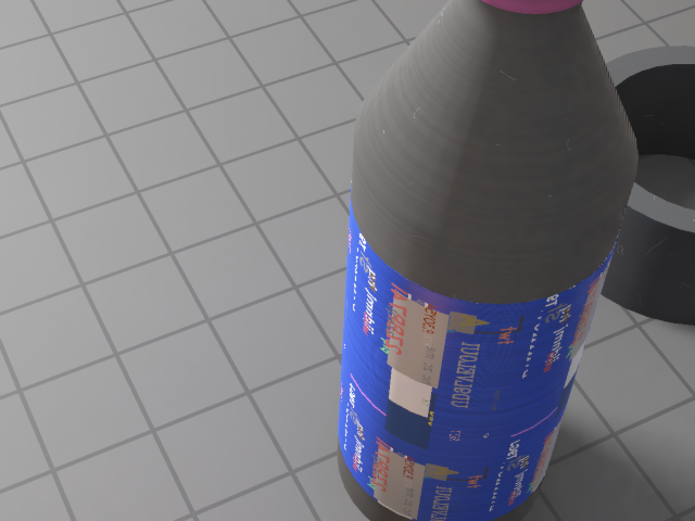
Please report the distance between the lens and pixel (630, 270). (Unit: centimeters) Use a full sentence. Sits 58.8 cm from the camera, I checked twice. Relative to the camera, pixel (630, 270) sits at a depth of 58.8 cm.
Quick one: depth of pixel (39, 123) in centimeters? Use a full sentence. The z-distance from the camera to pixel (39, 123) is 67.5 cm.
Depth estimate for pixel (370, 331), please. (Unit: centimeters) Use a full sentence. Pixel (370, 331) has a depth from the camera of 43.7 cm.
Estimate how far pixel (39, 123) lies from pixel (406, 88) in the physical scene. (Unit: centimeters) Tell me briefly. Straight-line distance, pixel (406, 88) to pixel (39, 123): 35.2 cm.
